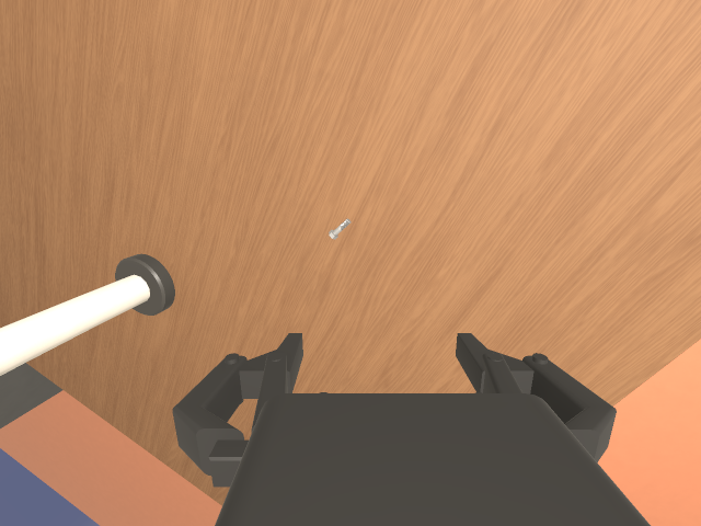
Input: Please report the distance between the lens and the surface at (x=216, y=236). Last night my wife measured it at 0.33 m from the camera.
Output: 0.33 m.
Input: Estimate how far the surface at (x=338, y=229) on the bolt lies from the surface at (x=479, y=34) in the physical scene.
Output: 0.168 m.
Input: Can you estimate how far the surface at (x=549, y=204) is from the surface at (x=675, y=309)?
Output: 0.115 m.
